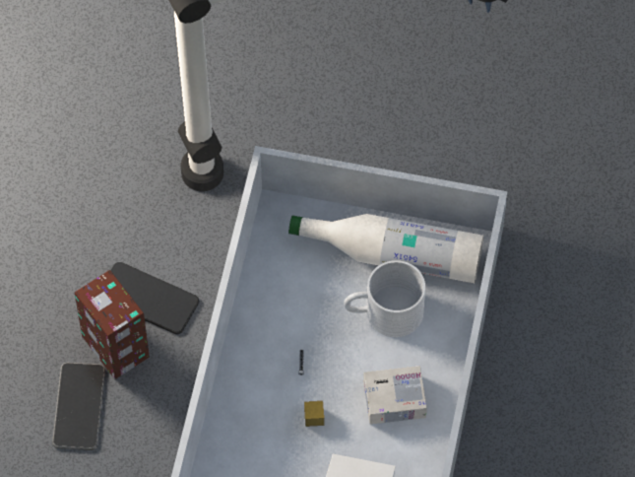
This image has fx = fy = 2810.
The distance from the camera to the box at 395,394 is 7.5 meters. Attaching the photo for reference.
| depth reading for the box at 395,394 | 7.5 meters |
